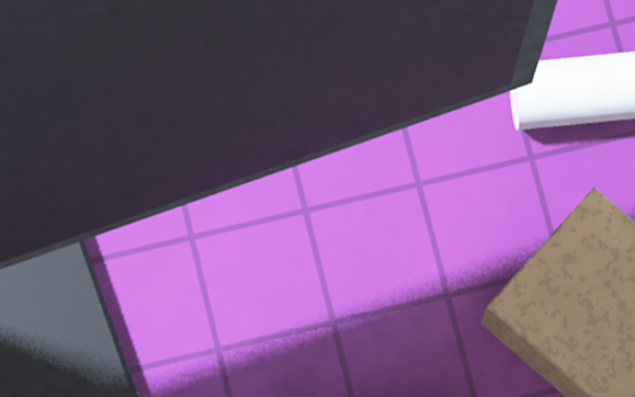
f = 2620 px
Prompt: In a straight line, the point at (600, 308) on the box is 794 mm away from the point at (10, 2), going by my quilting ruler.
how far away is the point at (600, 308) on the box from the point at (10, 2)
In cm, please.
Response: 79.4

